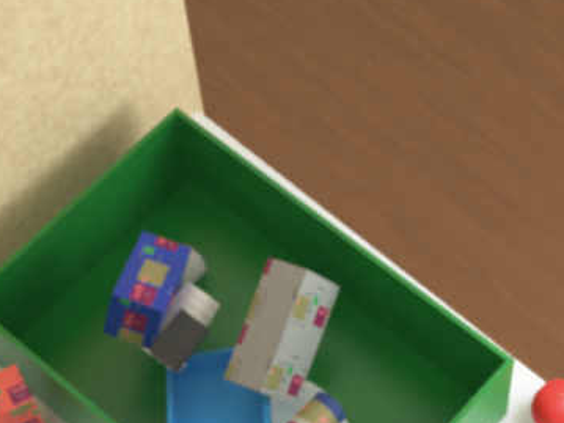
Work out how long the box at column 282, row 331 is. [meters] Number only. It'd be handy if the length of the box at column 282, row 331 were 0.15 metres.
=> 0.17
